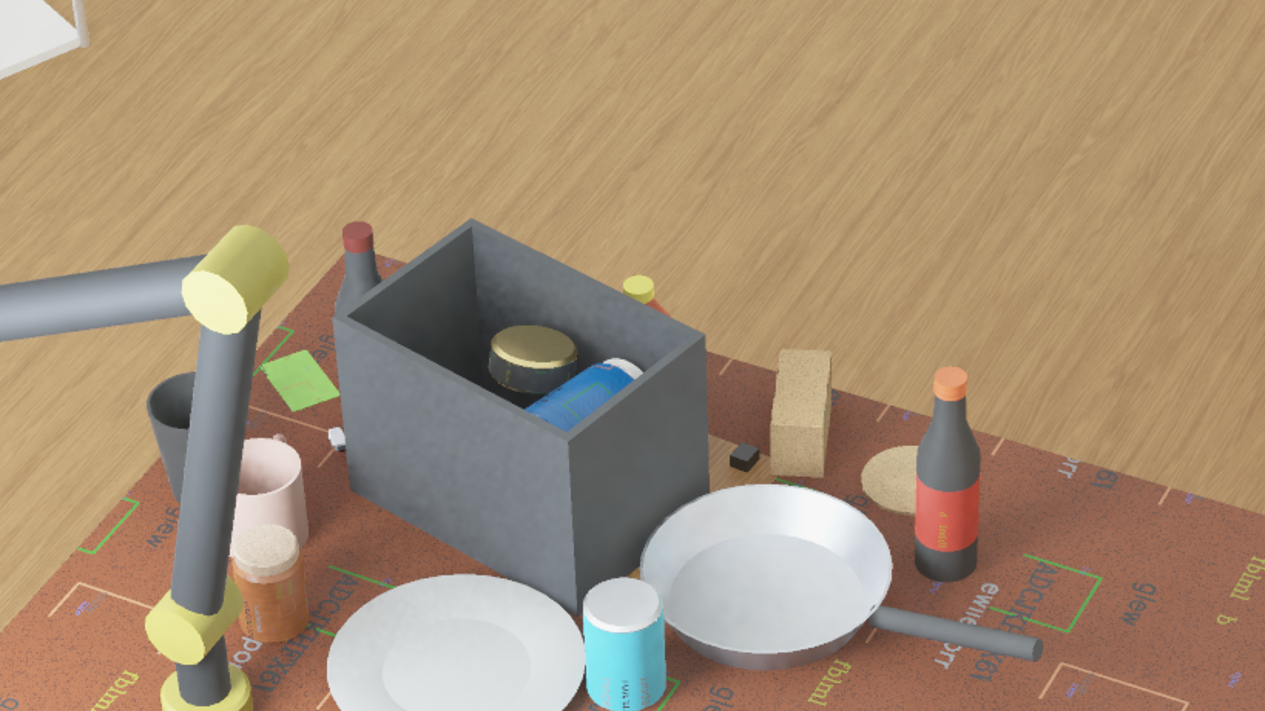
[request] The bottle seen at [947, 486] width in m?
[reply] Approx. 0.06 m.
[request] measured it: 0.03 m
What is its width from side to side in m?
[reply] 0.03 m.
